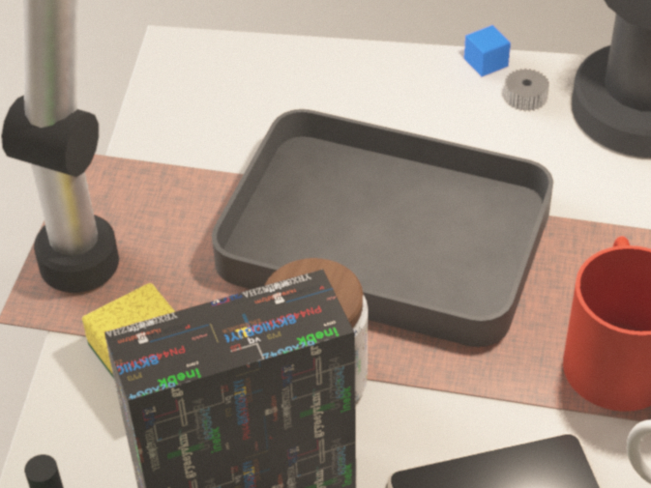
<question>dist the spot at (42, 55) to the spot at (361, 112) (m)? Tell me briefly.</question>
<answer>Roughly 0.39 m in a straight line.</answer>
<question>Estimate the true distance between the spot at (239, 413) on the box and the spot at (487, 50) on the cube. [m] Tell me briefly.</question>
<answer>I'd say 0.574 m.</answer>
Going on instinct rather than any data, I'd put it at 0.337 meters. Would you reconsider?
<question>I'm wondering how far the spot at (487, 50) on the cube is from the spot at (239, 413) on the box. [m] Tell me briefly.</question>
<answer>Around 0.574 m, point to point.</answer>
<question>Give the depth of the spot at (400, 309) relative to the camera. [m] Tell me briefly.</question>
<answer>Roughly 1.191 m.</answer>
